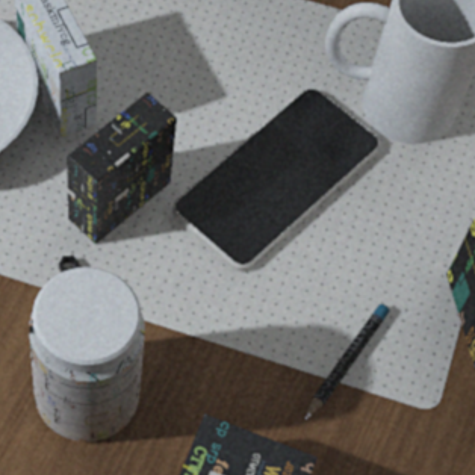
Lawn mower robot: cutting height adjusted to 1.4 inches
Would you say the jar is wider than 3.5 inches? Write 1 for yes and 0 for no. 0
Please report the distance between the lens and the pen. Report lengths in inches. 36.6 inches
